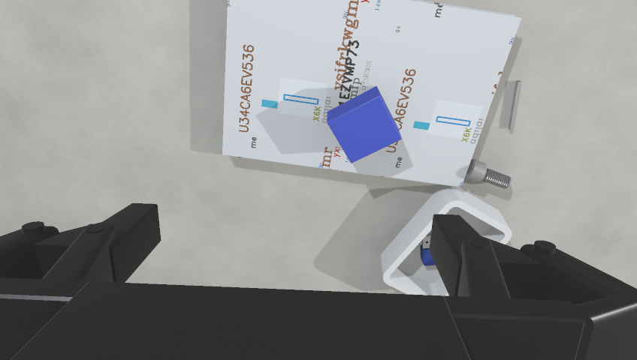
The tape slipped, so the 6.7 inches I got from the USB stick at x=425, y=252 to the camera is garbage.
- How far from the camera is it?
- 13.9 inches
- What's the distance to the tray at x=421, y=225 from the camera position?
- 13 inches
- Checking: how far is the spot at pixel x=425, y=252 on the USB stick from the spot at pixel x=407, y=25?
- 7 inches
